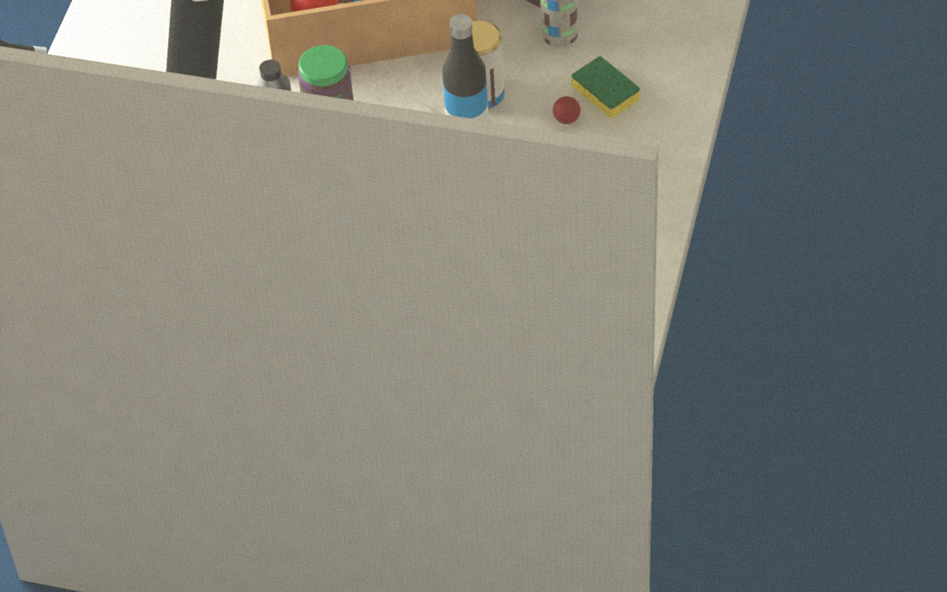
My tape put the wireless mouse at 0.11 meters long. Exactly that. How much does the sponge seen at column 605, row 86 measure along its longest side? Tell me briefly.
Along its longest axis, the sponge seen at column 605, row 86 measures 0.09 meters.
